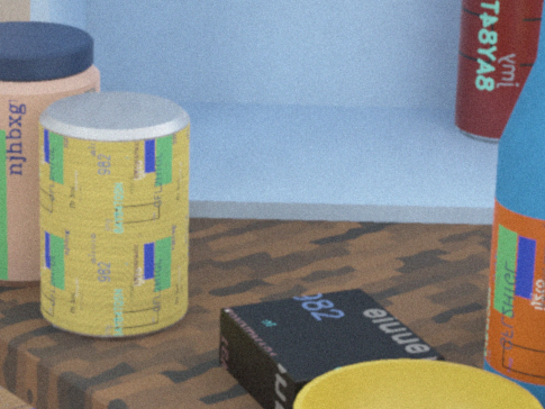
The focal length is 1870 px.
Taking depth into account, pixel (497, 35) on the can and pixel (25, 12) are 2310mm apart.
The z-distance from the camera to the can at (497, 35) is 1198mm.
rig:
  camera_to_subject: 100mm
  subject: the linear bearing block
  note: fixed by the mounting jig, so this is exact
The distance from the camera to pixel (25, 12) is 3418mm.
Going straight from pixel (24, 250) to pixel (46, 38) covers 111mm.
